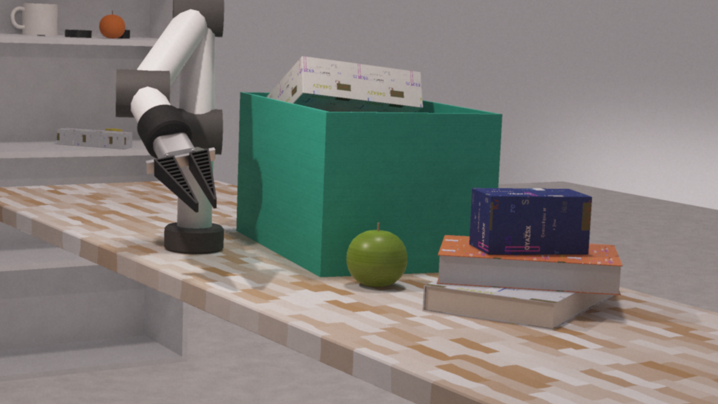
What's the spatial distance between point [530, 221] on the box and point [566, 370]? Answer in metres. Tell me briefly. It's about 0.31 m.
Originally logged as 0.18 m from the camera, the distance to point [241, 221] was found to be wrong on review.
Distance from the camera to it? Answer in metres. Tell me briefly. I'd estimate 2.11 m.
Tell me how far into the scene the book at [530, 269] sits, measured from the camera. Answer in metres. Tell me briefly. Its depth is about 1.6 m.
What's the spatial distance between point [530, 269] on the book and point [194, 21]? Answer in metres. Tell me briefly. Somewhere around 0.63 m.
